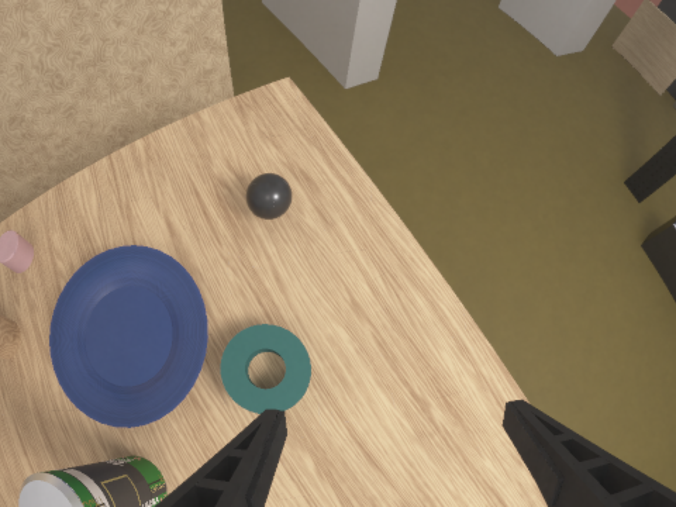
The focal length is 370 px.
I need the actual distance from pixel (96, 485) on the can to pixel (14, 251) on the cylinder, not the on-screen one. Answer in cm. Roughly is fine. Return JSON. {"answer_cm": 26}
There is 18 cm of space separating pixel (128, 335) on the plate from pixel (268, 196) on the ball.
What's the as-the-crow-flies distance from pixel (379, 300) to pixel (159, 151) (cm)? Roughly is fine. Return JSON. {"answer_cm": 29}
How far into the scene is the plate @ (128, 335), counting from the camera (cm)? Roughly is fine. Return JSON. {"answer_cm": 30}
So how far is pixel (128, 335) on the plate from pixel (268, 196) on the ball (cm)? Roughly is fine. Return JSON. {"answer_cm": 18}
